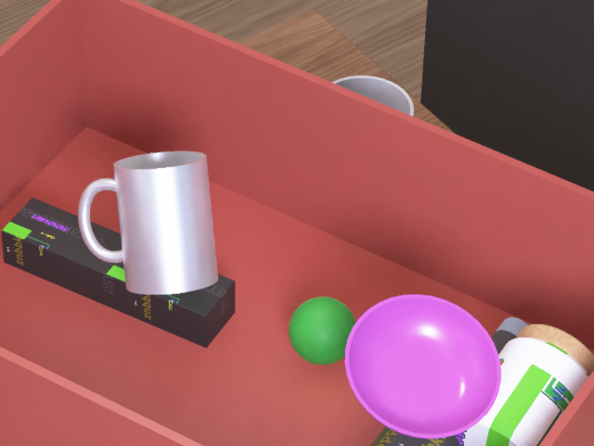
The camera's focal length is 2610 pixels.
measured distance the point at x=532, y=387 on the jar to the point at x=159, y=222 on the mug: 0.34 m.
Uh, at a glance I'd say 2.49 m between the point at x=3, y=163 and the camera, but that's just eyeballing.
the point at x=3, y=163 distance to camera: 2.28 m.
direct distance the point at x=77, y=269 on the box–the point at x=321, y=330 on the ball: 0.22 m.
